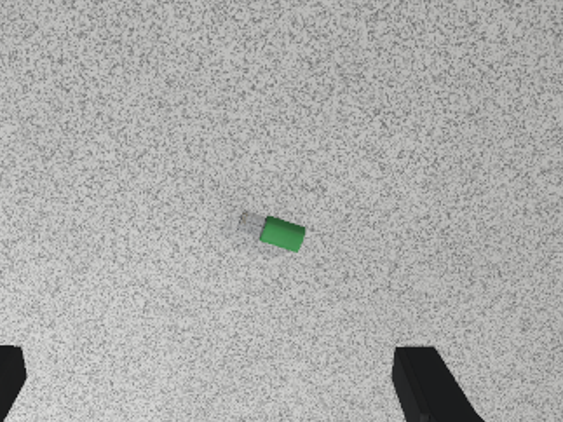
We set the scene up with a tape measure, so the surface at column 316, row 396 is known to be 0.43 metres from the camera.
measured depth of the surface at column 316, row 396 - 0.43 metres
